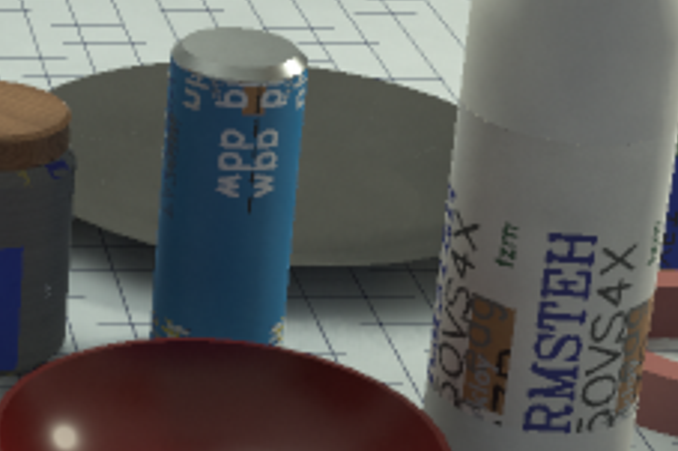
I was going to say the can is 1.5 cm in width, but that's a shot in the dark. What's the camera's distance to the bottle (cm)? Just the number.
85.1

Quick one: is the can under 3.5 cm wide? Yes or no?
No.

